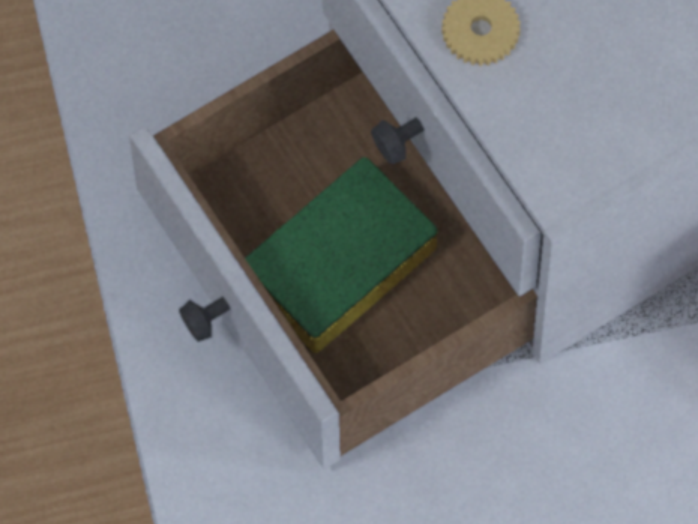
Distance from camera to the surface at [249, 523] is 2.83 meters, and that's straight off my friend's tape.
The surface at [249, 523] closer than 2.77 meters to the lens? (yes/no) No
